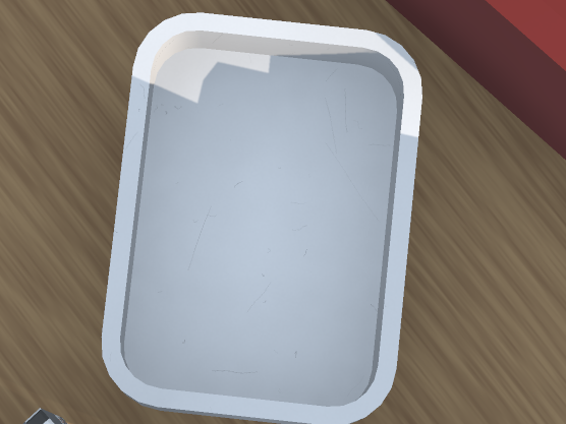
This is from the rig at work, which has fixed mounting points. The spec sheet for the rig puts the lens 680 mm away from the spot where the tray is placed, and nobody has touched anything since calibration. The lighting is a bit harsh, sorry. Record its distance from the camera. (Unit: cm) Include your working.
Distance from the camera: about 68.0 cm, as given
So the depth is 68.0 cm.
